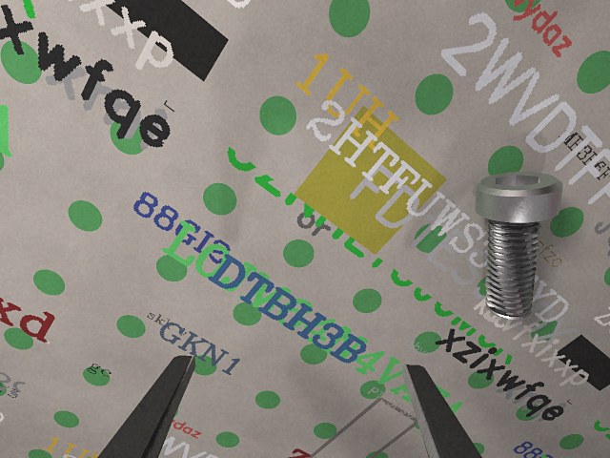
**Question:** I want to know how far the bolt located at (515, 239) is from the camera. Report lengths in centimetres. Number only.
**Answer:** 13

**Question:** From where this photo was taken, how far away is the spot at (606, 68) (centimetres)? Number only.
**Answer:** 13

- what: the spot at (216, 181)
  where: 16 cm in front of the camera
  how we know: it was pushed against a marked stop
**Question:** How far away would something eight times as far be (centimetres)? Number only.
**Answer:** 128

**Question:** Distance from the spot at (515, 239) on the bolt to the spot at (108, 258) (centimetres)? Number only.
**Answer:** 21

